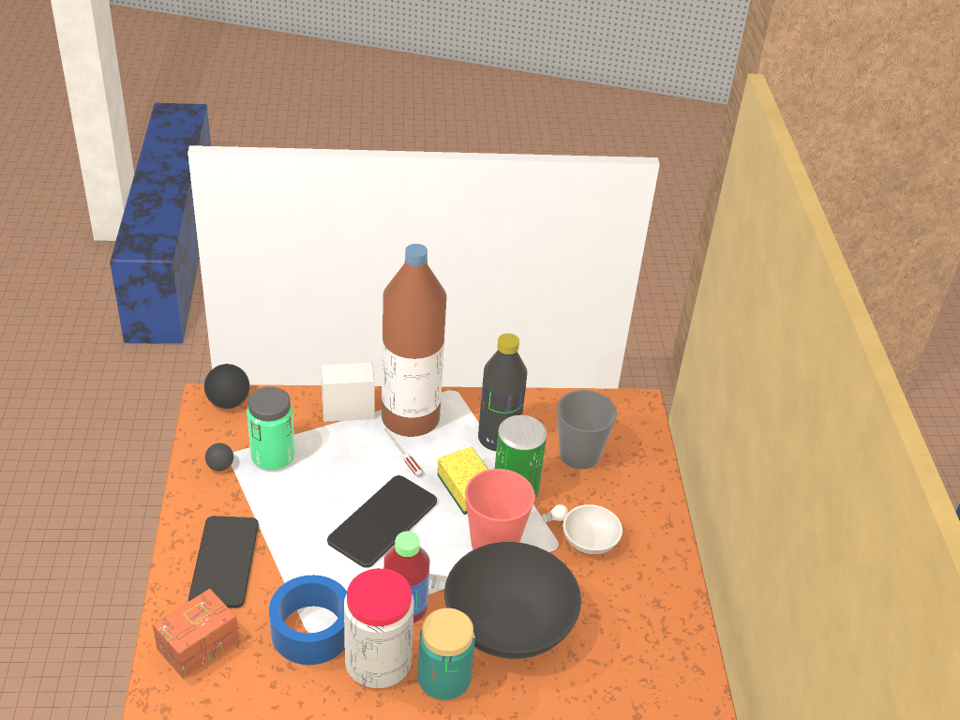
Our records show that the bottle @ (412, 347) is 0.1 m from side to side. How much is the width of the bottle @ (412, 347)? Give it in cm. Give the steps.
Real size = 10.0 cm (as stated)
Answer: 10.0 cm
